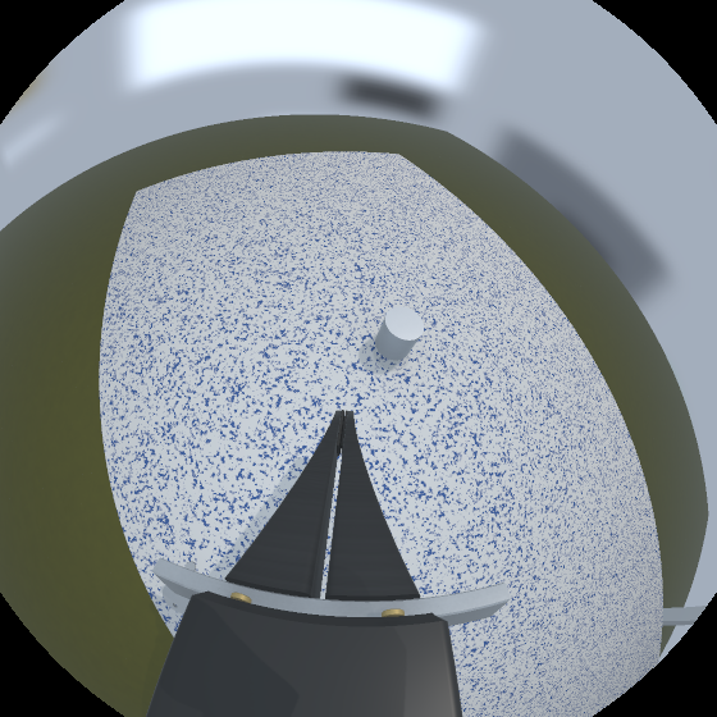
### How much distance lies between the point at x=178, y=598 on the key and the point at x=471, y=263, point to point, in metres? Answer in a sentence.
The distance from the point at x=178, y=598 on the key to the point at x=471, y=263 is 0.448 m.

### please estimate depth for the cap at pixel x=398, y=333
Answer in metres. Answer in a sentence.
The z-distance from the camera to the cap at pixel x=398, y=333 is 0.192 m.

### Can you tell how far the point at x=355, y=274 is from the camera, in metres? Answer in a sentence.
The depth of the point at x=355, y=274 is 0.257 m.

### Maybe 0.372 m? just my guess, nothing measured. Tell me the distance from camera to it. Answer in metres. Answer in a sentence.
The camera sees the point at x=355, y=274 at a depth of 0.257 m.

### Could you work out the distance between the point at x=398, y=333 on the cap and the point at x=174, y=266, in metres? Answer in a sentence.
Measured point to point, the point at x=398, y=333 on the cap and the point at x=174, y=266 are 0.24 m apart.

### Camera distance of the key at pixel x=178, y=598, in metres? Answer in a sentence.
Relative to the camera, the key at pixel x=178, y=598 sits at a depth of 0.097 m.

